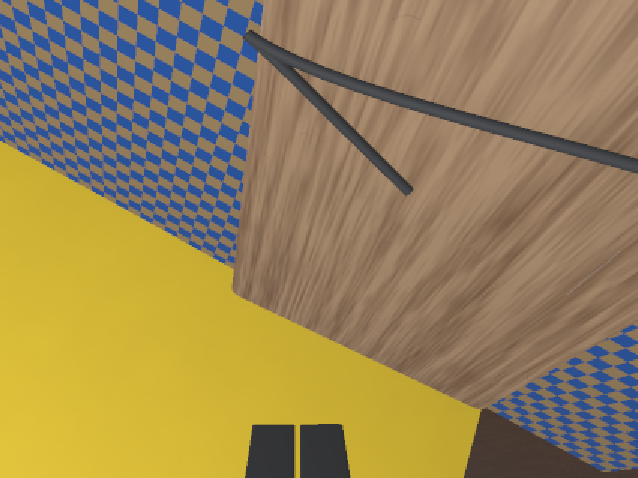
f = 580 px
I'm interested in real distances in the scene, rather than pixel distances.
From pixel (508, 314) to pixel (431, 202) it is 10.3 centimetres.
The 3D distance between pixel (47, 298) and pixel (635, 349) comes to 58 centimetres.
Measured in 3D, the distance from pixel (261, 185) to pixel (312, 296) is 12.3 centimetres.
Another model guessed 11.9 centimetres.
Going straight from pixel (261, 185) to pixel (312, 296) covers 12.3 centimetres.
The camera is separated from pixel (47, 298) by 64.8 centimetres.
